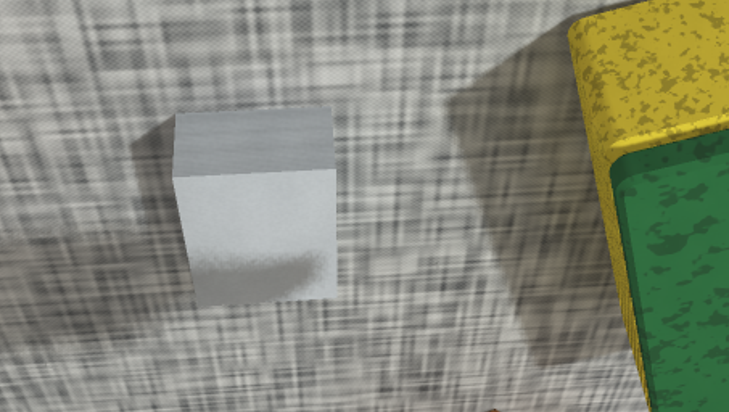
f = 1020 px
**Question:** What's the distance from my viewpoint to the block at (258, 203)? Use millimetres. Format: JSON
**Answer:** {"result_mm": 182}

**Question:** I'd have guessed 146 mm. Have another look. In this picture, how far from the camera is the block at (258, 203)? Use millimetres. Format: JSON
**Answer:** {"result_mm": 182}

